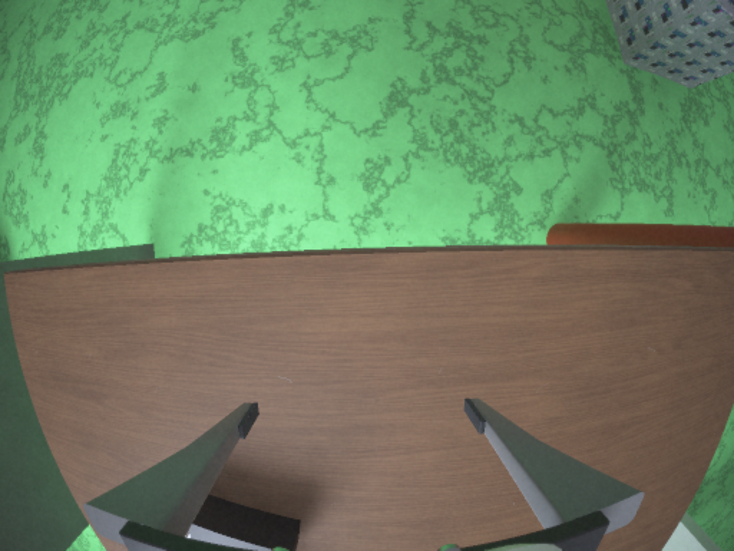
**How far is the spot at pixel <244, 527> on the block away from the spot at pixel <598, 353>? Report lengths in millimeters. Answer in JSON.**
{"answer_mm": 297}

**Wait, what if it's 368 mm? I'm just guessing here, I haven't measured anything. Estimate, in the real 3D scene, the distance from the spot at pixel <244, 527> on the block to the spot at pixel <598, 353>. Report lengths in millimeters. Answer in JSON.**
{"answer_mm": 297}

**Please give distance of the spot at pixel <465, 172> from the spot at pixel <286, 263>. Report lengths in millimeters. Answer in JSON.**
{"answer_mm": 690}

